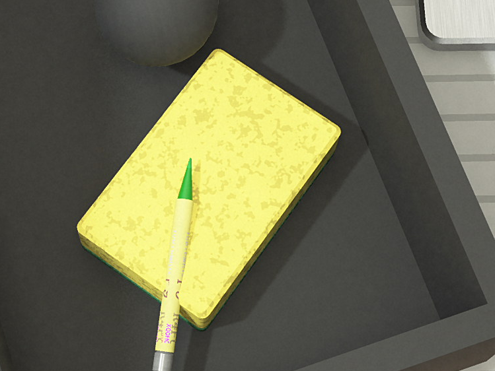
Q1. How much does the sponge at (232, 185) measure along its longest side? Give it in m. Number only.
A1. 0.103

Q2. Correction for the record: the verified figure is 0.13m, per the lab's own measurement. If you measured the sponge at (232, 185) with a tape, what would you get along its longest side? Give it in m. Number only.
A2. 0.13

